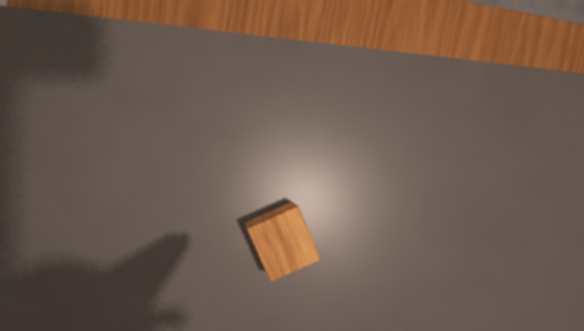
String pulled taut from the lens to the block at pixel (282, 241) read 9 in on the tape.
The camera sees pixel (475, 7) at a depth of 11 in.
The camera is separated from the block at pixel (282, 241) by 9 in.
